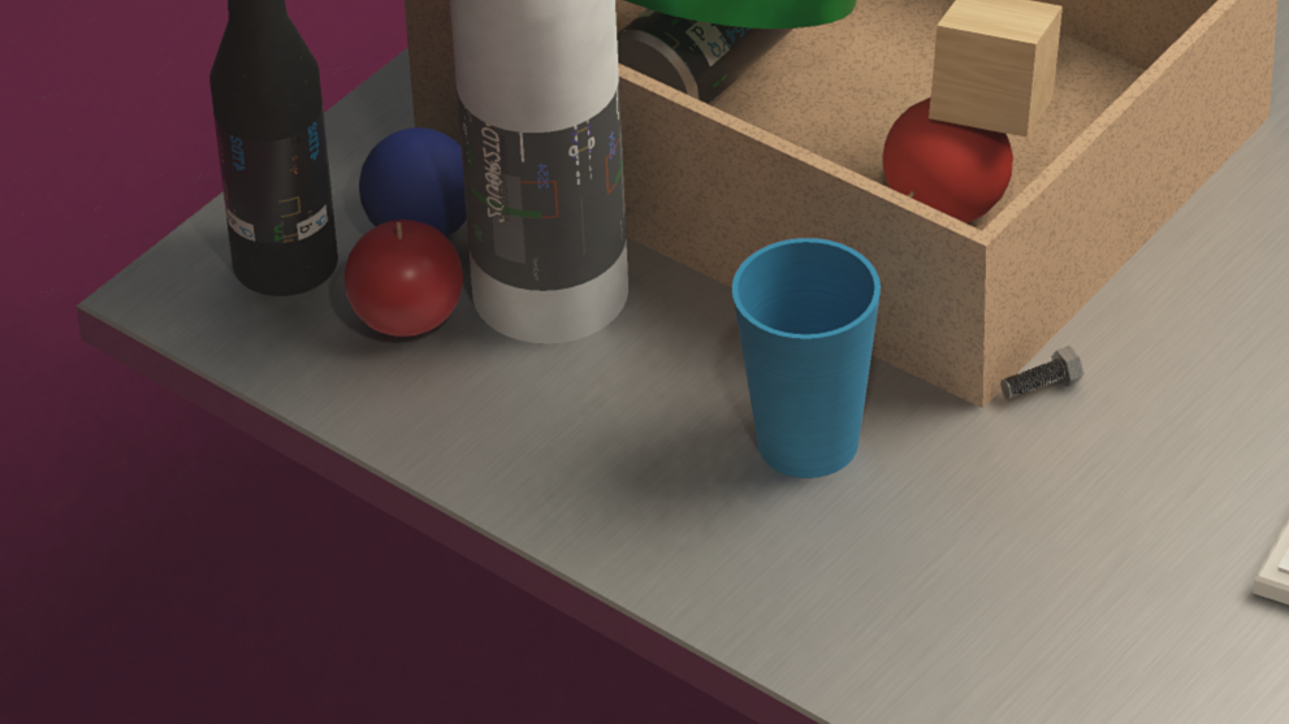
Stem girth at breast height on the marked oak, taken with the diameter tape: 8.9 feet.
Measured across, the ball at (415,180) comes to 0.2 feet.
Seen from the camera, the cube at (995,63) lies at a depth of 8.7 feet.
